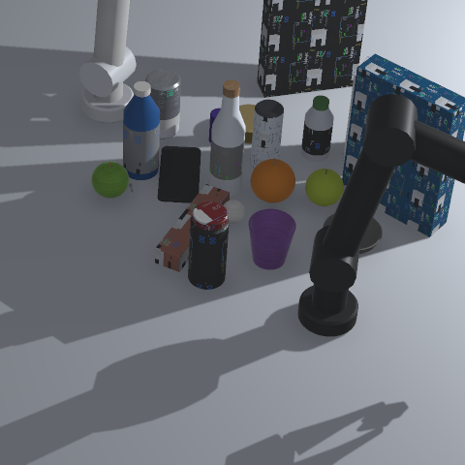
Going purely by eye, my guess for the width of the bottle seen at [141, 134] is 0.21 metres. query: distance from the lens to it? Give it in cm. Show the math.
Physical size ~ 6.4 cm
Opposite edges: (123, 130), (159, 130)
Apparent size = 159 - 123 = 36 px
Focal length ~ 1520 px
Depth = focal length * physical size / apparent size = 1520 * 6.4 / 36 = 270.2 cm
